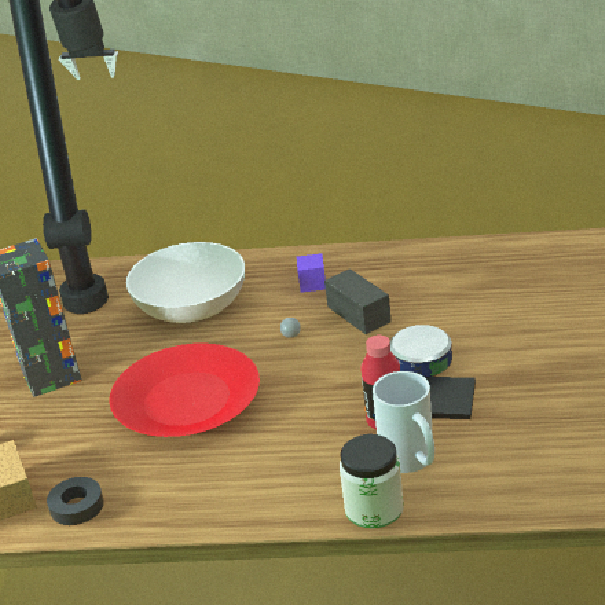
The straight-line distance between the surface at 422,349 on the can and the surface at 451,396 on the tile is 8 cm.
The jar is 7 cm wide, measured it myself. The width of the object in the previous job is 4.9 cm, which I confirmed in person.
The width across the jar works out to 7 cm.
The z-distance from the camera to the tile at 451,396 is 170 cm.
